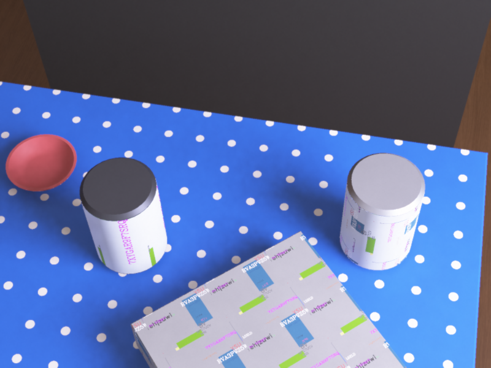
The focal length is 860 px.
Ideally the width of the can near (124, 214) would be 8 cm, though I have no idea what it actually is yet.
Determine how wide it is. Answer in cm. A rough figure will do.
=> Edge to edge, the can near (124, 214) spans 7 cm.
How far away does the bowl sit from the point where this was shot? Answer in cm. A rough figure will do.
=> The bowl has a depth from the camera of 97 cm.
